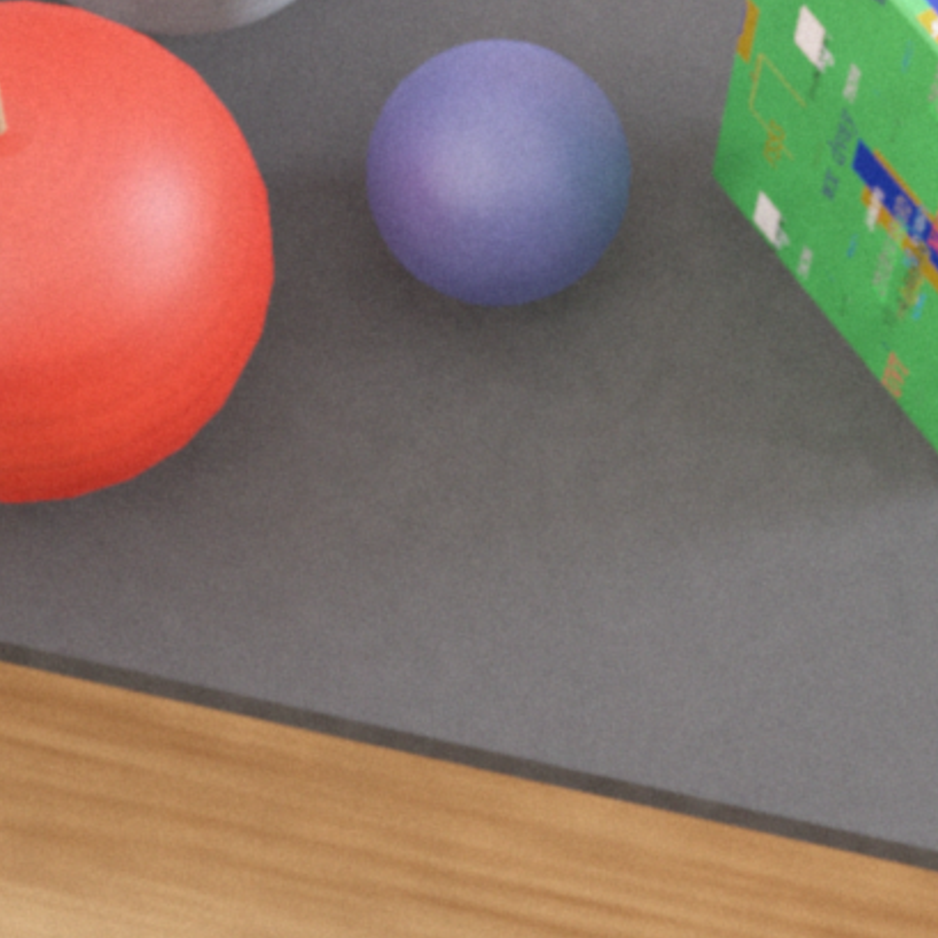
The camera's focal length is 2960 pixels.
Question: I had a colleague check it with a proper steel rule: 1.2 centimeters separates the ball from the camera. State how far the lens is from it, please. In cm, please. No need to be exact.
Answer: 1.2 centimeters can't be right. It looks like about 46 centimeters.

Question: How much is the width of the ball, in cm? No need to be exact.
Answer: It's about 4 centimeters across.

